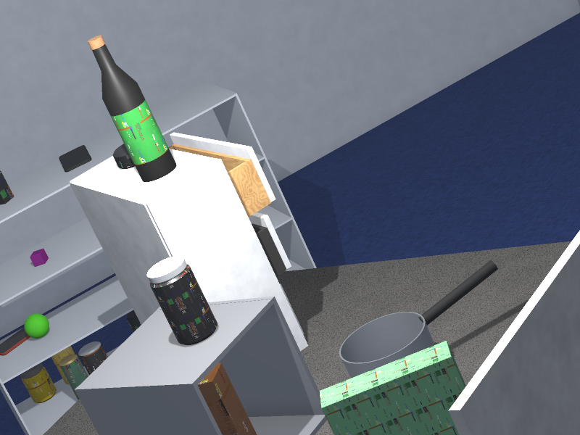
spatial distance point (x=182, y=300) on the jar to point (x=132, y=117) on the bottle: 0.49 metres
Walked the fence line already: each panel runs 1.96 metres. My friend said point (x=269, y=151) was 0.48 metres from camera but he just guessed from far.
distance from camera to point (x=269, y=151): 6.28 metres
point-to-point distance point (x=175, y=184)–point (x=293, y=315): 0.38 metres
